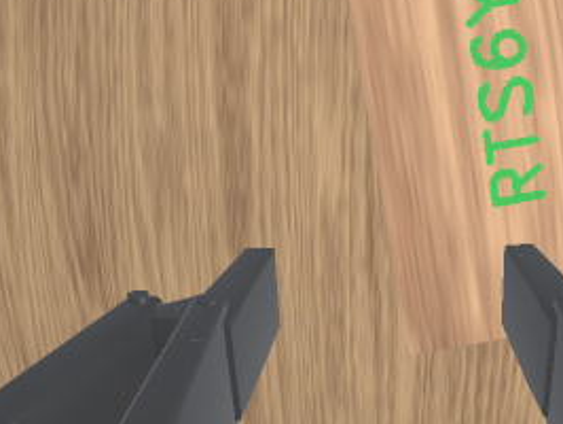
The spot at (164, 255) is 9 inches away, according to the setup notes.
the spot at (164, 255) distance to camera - 9 inches
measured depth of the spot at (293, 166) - 8 inches
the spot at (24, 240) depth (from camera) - 9 inches
